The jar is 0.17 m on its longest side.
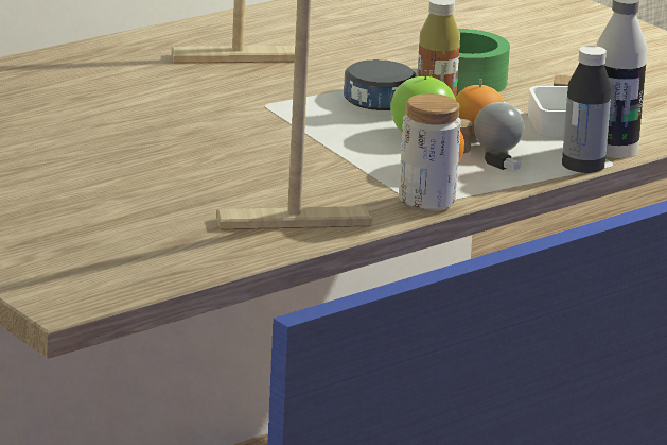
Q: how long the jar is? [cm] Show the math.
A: True span: about 17.0 cm (from the question)
So the length is 17.0 cm.
